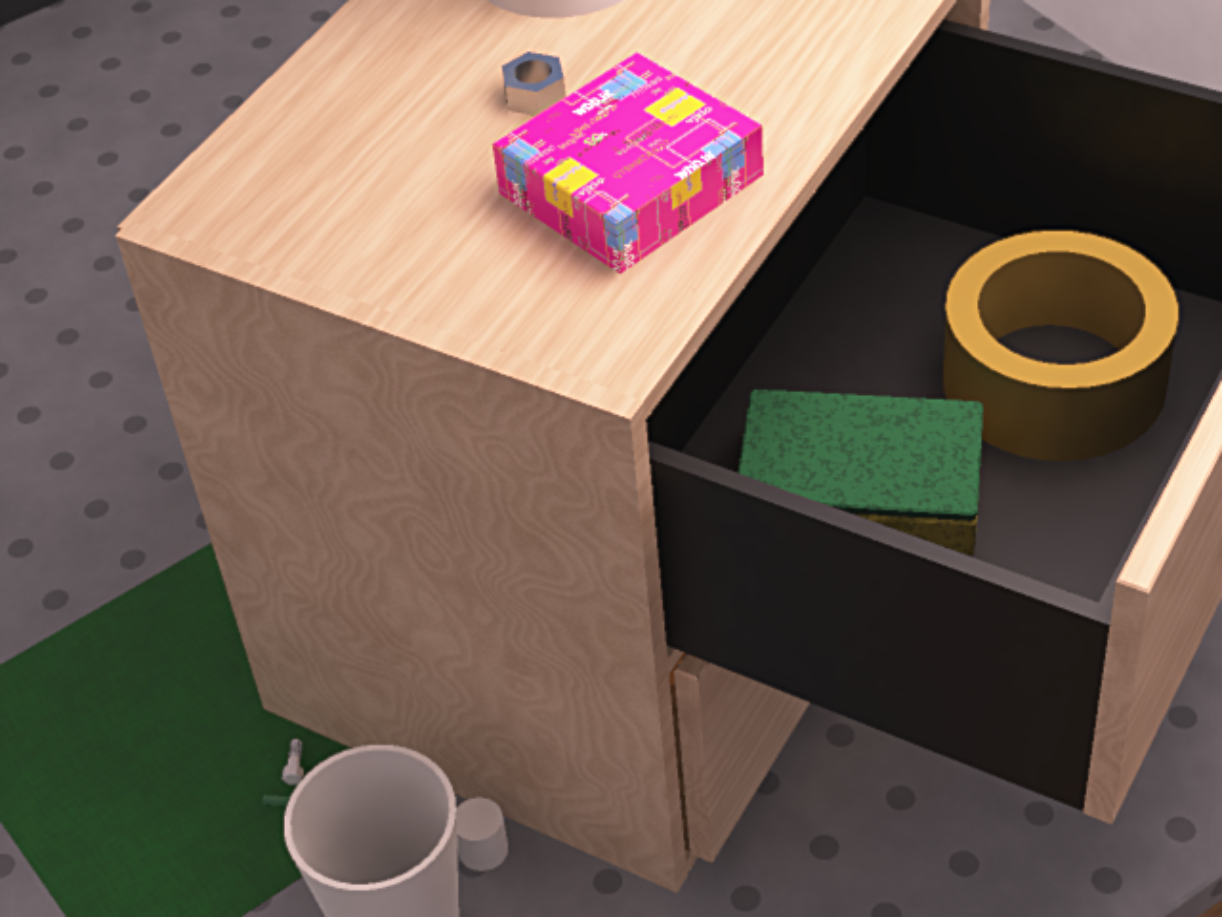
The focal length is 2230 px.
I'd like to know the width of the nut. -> About 2.6 centimeters across.
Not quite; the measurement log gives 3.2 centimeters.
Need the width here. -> The answer is 3.2 centimeters.
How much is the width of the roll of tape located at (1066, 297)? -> 12.5 centimeters wide.
